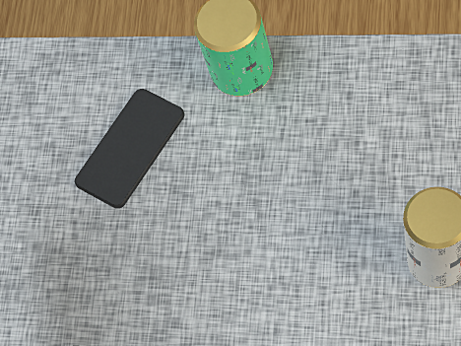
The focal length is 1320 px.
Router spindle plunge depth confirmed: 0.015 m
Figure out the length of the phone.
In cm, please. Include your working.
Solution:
Distance from the camera ≈ 151.3 cm
Edges: (95, 197), (162, 98)
Size in the image = √((162 − 95)² + (197 − 98)²) = 120 px
True size = distance from the camera × size in the image ÷ focal length = 151.3 × 120 ÷ 1320 = 13.8 cm
